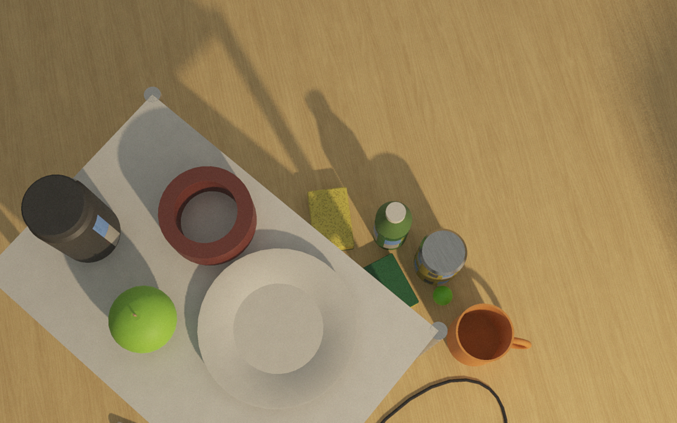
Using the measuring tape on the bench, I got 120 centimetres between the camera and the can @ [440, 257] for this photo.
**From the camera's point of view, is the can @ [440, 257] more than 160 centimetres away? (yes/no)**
no

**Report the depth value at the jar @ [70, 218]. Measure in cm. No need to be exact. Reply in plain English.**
The z-distance from the camera to the jar @ [70, 218] is 84 centimetres.

